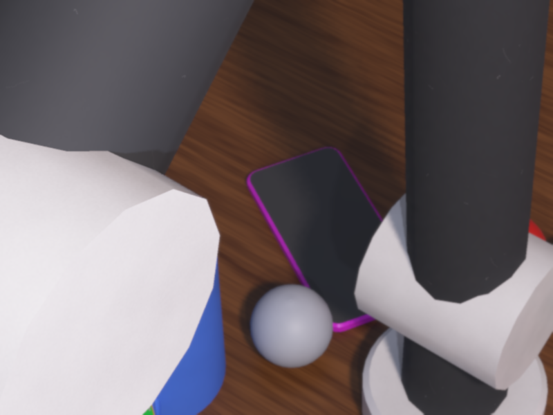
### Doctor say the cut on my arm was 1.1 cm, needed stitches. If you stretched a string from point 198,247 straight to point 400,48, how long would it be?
roughly 82.4 cm

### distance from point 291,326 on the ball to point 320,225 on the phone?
roughly 12.4 cm

